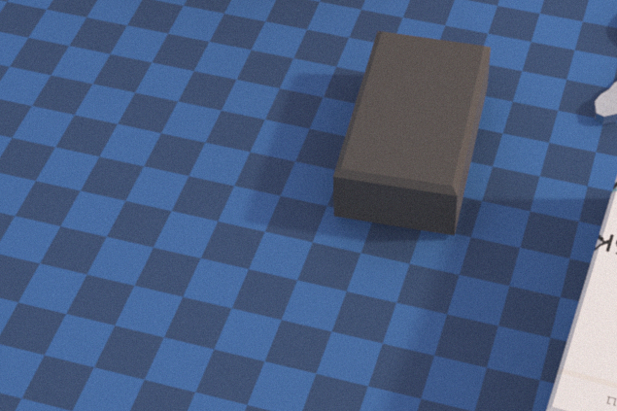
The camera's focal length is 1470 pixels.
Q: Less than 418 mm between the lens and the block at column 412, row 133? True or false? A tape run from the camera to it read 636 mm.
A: False.
